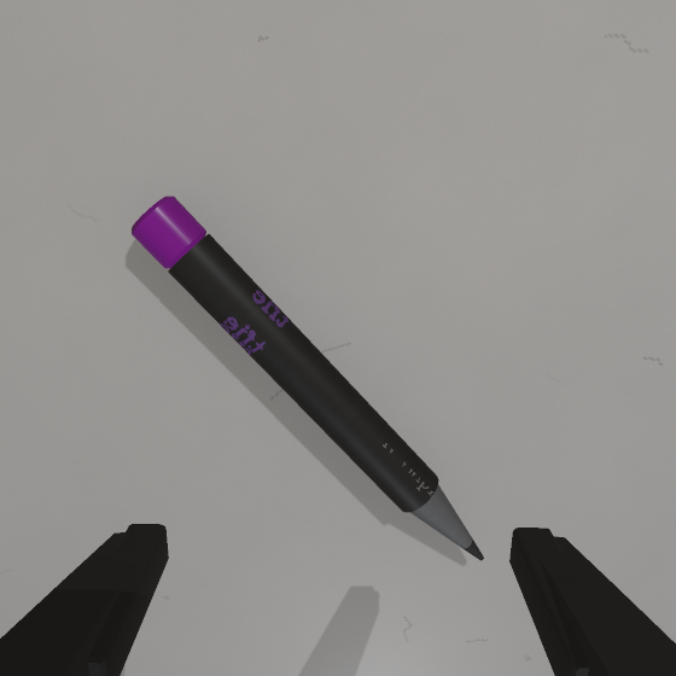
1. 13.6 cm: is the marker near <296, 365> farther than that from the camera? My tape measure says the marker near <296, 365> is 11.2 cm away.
No
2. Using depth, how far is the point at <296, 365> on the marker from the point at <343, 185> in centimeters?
Around 3.4 cm
